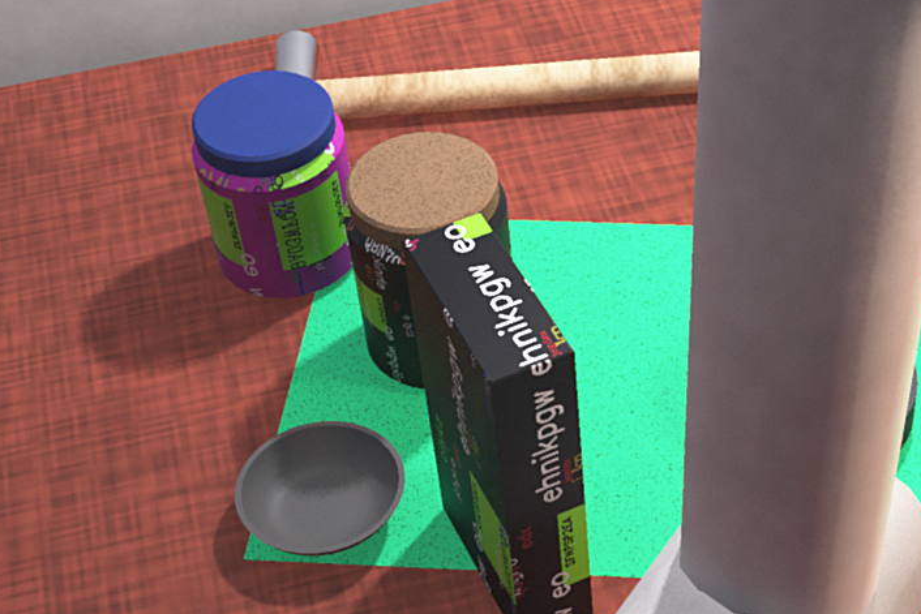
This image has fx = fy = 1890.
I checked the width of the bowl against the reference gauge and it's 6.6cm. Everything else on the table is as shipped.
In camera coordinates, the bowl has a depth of 76.1cm.
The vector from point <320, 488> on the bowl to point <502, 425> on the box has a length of 16.8cm.
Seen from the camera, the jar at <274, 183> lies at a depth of 79.1cm.
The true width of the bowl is 6.6cm.
